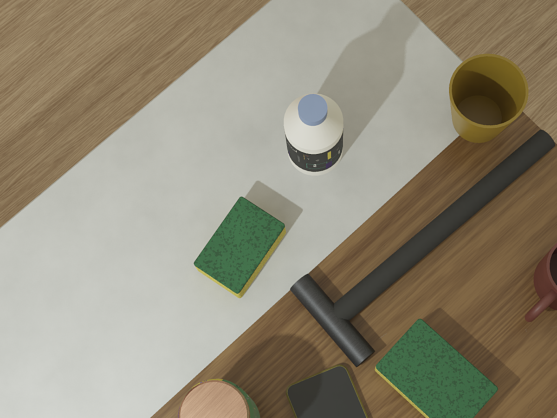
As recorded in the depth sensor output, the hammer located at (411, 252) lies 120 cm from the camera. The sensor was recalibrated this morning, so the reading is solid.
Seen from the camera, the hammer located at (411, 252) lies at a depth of 120 cm.
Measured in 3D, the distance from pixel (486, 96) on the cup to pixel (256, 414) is 45.1 cm.
